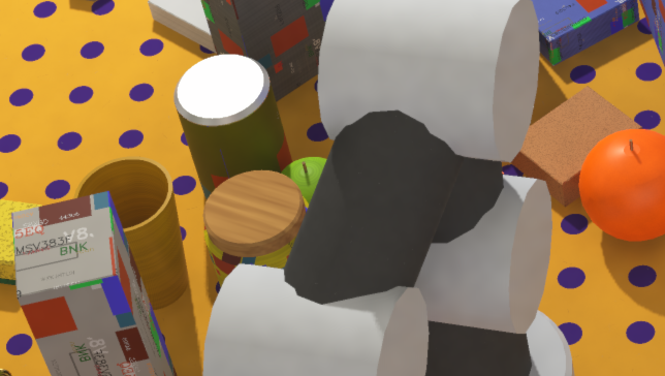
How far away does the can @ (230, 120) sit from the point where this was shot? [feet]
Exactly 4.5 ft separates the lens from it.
4.5 ft
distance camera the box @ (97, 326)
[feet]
around 4 ft
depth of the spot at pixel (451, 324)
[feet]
around 4 ft
